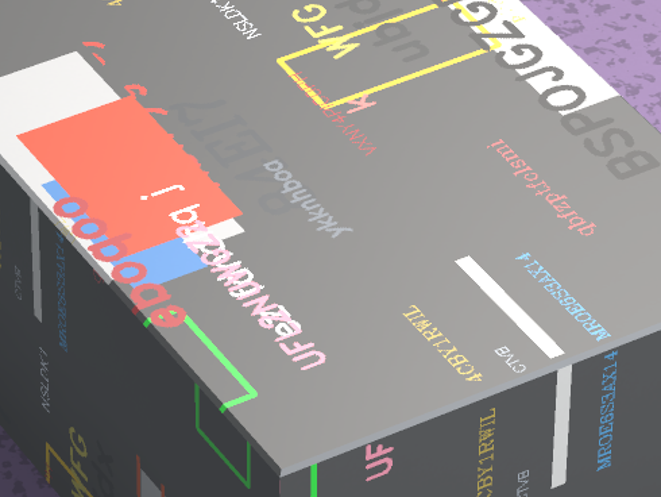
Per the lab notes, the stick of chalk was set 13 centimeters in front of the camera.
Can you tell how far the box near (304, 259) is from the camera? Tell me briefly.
About 81.5 centimeters from the camera.
